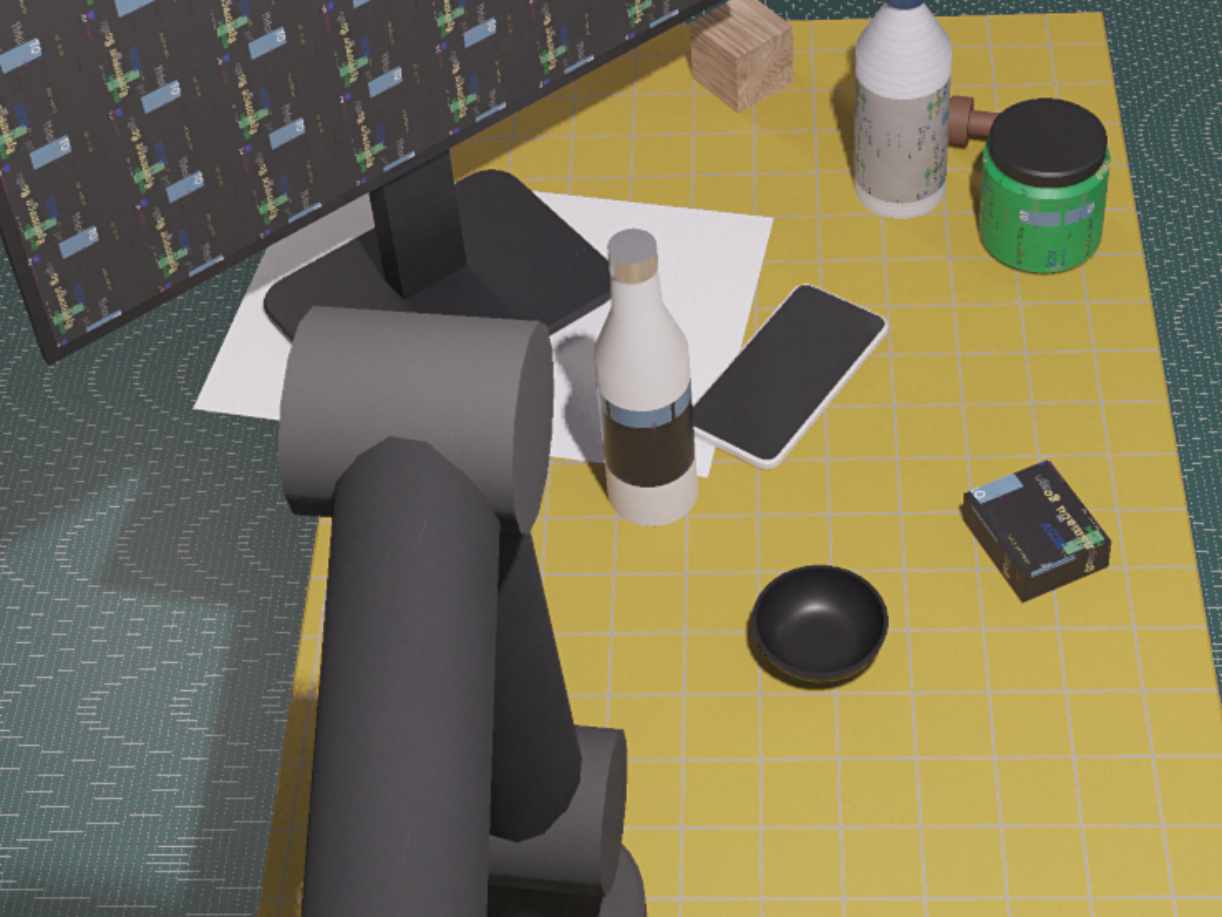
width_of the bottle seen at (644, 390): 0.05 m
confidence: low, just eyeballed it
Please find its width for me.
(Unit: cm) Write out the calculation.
Distance: about 149.1 cm
Edges: (595, 380), (689, 373)
Size in the image = sqrt((689 - 595)^2 + (380 - 373)^2) = 94 px
Focal length: about 2400 px
Real size = distance * size in the image / focal length = 149.1 * 94 / 2400 = 5.8 cm
